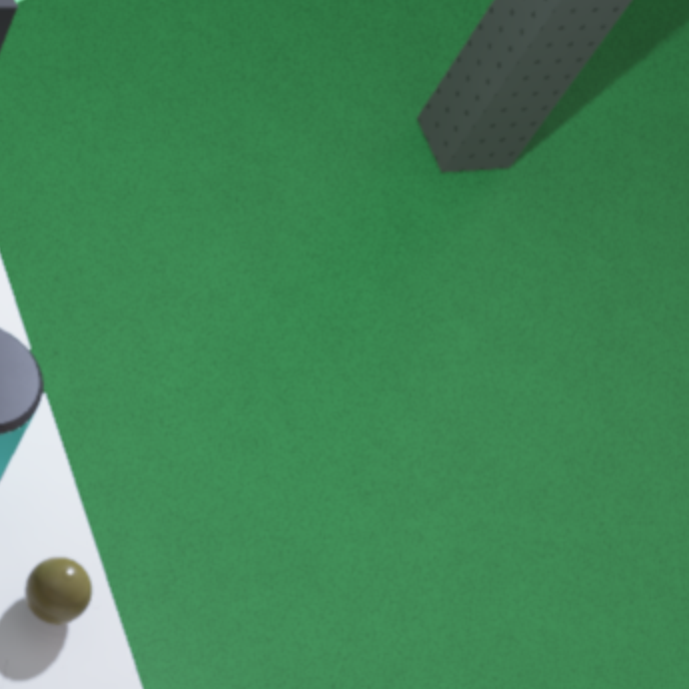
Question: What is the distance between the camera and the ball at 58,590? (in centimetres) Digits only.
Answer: 117.2

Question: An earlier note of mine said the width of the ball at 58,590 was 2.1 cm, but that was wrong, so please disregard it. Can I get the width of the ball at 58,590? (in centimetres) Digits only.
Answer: 3.7

